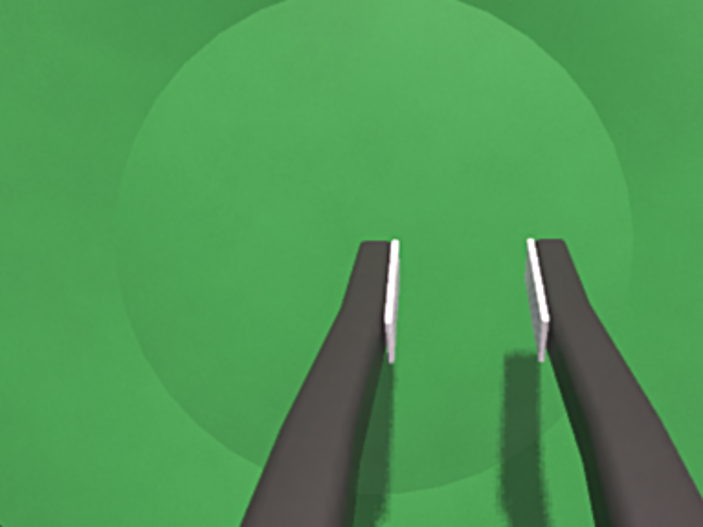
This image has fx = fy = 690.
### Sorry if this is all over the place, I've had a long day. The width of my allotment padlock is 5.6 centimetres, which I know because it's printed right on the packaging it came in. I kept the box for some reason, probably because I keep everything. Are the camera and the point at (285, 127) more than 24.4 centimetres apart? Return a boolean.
False

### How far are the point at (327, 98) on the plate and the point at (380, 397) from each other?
About 8.3 centimetres.

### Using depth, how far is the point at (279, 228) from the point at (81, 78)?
About 6.2 centimetres.

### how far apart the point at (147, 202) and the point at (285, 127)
About 4.2 centimetres.

